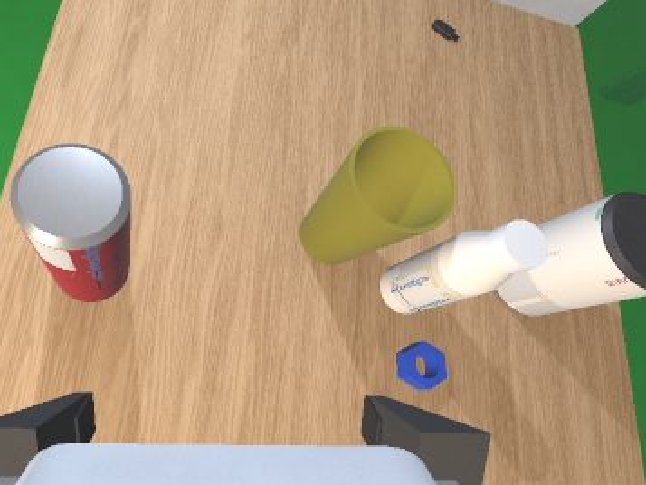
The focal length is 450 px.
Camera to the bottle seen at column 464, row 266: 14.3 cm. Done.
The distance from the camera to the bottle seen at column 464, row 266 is 14.3 cm.
